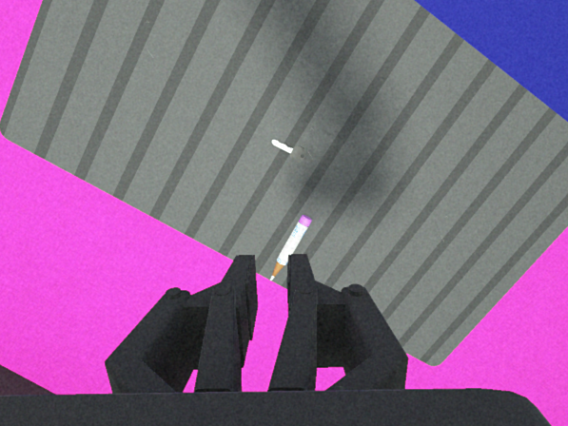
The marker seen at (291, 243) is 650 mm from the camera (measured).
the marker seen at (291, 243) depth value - 650 mm
